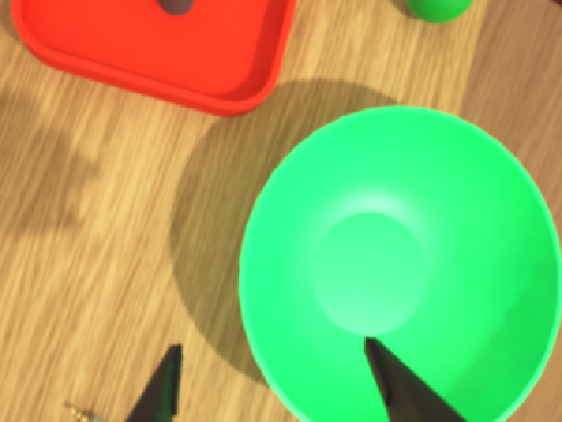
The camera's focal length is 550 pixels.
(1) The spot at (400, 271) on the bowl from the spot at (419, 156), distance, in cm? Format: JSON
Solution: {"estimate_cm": 7.4}
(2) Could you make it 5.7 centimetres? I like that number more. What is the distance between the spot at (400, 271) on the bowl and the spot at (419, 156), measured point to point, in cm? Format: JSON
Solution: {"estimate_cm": 7.4}
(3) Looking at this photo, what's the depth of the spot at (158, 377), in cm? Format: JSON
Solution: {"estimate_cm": 15}
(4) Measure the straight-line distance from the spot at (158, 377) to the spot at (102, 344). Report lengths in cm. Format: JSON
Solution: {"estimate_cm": 17.7}
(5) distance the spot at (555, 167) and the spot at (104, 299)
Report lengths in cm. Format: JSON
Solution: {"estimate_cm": 31.6}
